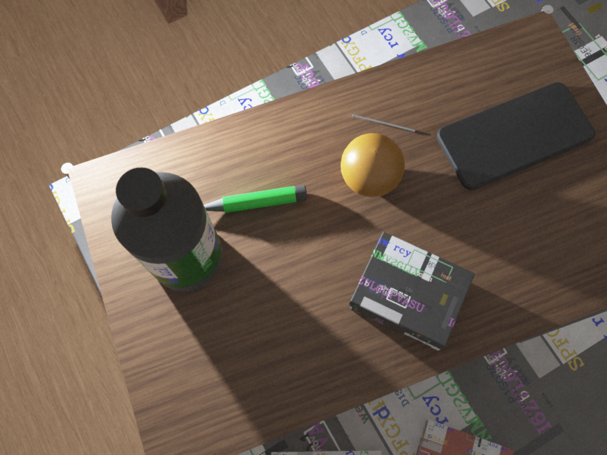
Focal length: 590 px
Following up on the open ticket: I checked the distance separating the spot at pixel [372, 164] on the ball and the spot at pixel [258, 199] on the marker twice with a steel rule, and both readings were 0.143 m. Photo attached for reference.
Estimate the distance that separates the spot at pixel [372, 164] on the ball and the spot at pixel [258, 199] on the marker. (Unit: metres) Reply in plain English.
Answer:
A straight line from the spot at pixel [372, 164] on the ball to the spot at pixel [258, 199] on the marker would be 0.143 m long.
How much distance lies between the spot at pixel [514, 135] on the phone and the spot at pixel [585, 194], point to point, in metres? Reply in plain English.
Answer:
The distance from the spot at pixel [514, 135] on the phone to the spot at pixel [585, 194] is 0.112 m.
